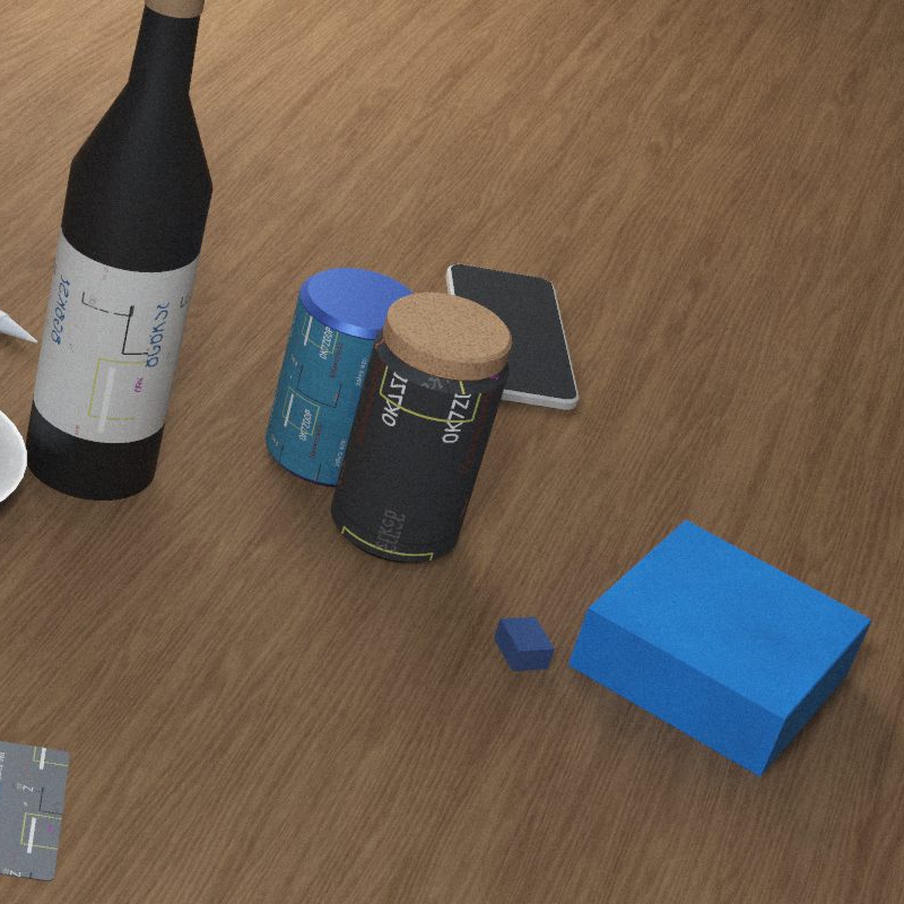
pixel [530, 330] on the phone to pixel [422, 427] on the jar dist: 30.9 centimetres.
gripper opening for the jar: 7.3 centimetres.
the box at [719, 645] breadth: 12.4 centimetres.
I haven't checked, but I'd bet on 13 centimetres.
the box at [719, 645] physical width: 12.4 centimetres.
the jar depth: 117.9 centimetres.
